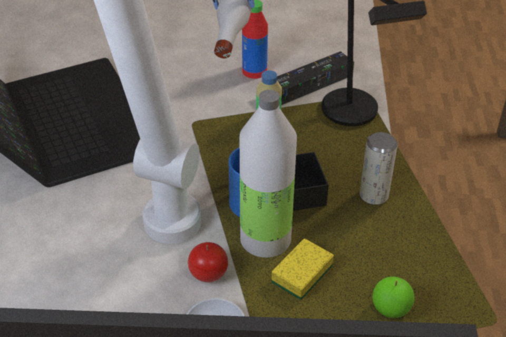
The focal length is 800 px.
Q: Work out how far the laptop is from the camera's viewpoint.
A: Its depth is about 1.59 m.
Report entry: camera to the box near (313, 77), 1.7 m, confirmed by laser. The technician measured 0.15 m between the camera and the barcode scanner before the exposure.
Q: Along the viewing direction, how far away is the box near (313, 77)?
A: 1.7 m.
